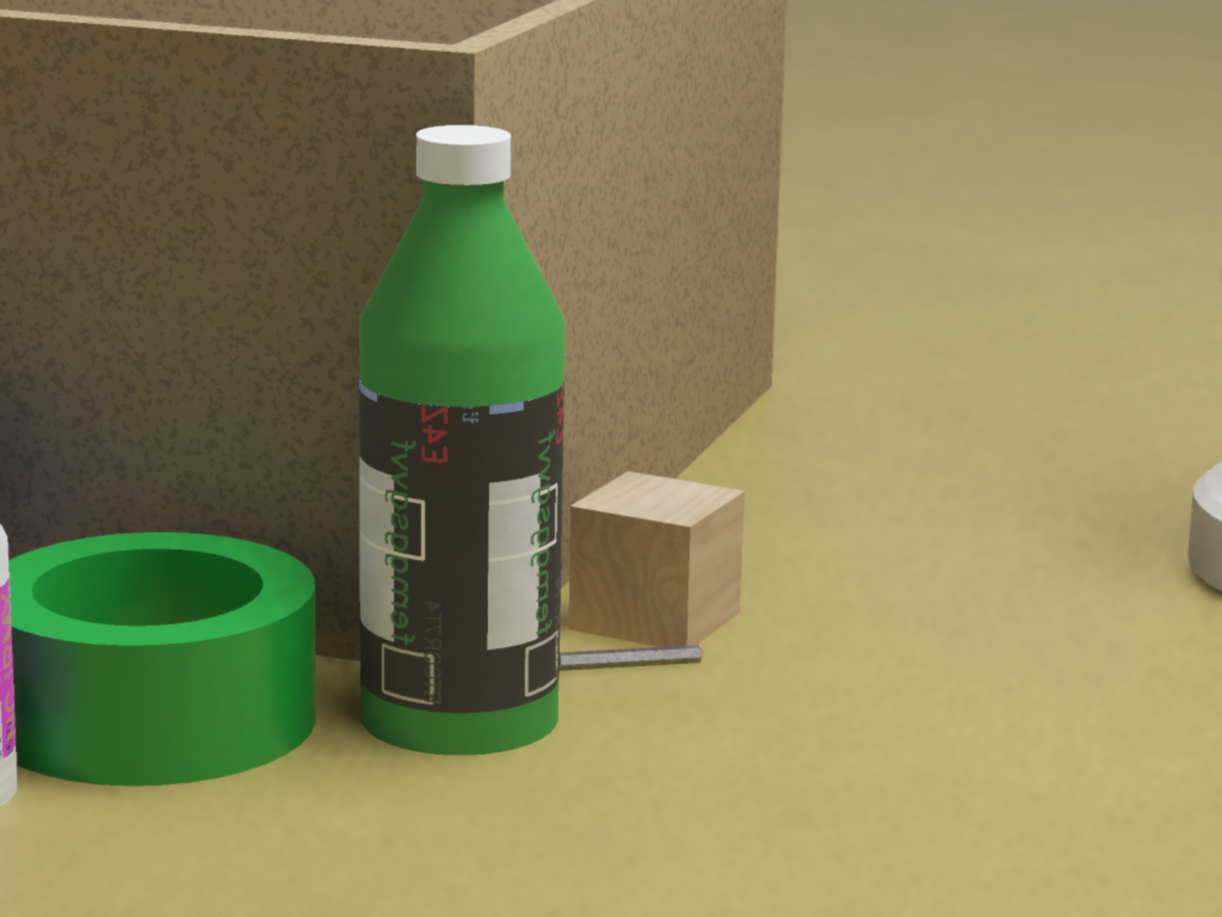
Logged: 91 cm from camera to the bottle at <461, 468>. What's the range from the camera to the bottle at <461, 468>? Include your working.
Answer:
Distance ≈ 91.0 cm (from the question)
So the depth is 91.0 cm.
